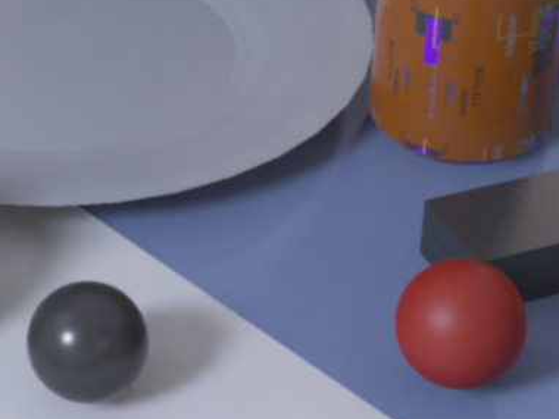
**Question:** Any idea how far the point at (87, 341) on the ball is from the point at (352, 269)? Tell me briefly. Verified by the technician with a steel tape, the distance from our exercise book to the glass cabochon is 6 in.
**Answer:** About 5 in, straight-line.

